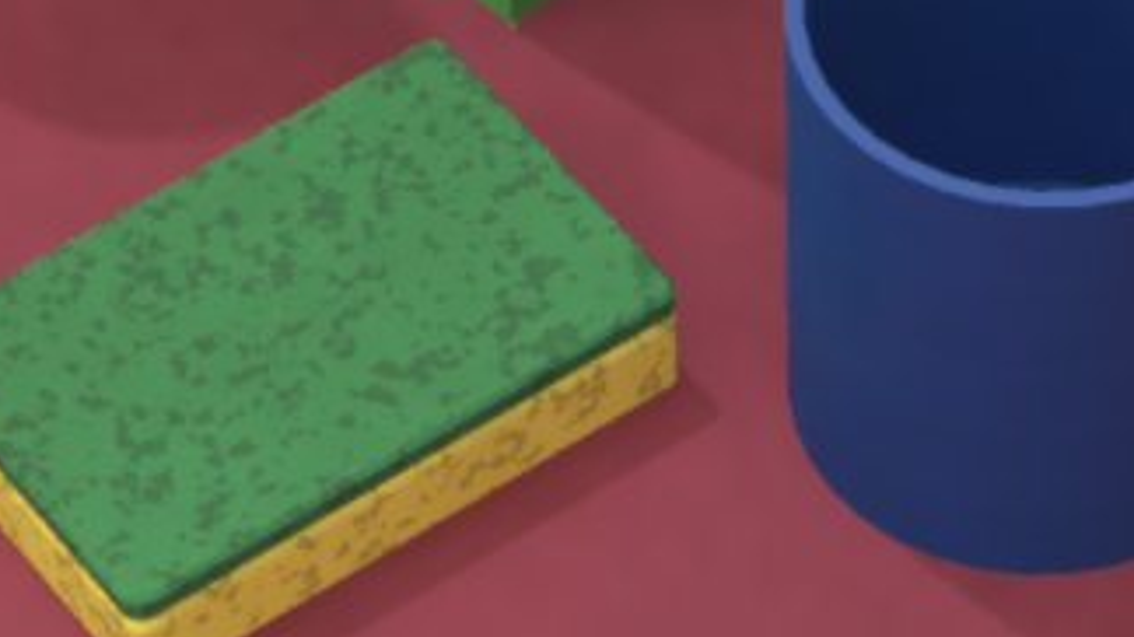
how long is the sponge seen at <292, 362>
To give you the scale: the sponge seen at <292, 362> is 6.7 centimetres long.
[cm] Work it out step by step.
Physical span ≈ 6.7 cm (your figure)
Answer: 6.7 cm
